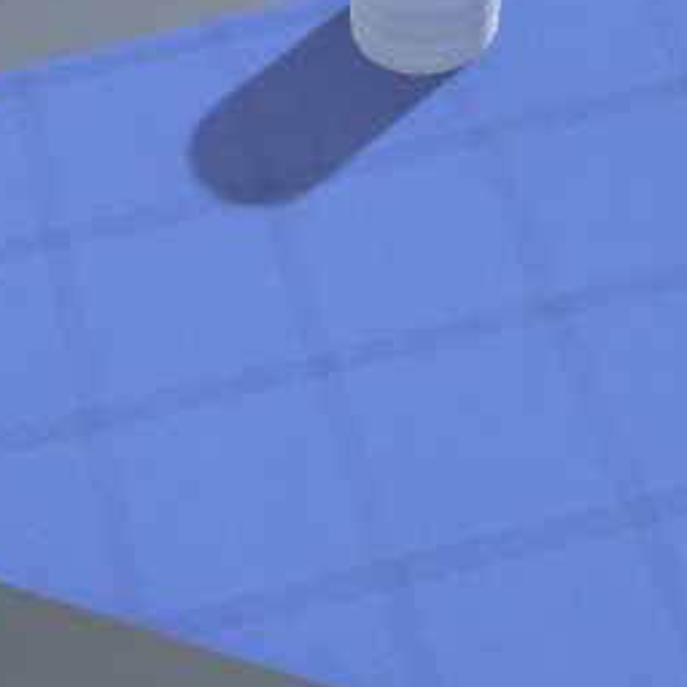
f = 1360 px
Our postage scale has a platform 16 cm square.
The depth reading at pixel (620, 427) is 21 cm.
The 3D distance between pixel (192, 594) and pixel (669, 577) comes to 7 cm.
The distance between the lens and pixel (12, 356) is 22 cm.
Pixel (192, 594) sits 20 cm from the camera.
